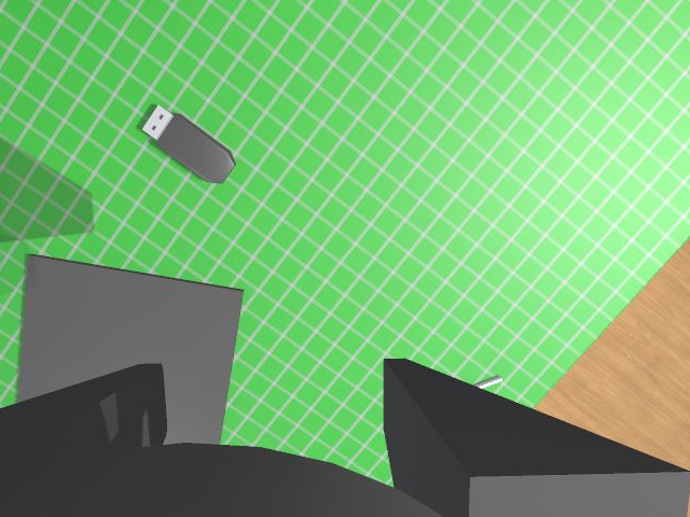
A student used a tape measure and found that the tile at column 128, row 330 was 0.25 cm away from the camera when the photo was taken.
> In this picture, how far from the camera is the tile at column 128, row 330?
I think there's been a mix-up: it looks like 28.4 cm, not 0.25 cm.
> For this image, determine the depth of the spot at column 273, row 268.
The camera is 28.4 cm from the spot at column 273, row 268.
